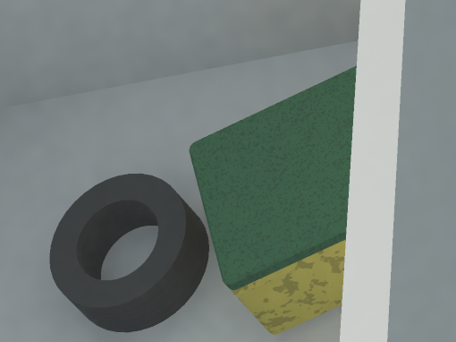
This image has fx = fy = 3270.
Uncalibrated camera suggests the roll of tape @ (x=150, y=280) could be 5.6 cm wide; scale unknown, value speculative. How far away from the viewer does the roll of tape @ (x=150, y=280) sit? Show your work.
Actual size ≈ 5.2 cm
Endpoints: (76, 306), (183, 199)
Size in the image = √((183 − 76)² + (306 − 199)²) = 151 px
Depth = focal length × actual size / size in the image = 3270 × 5.2 / 151 = 112.6 cm
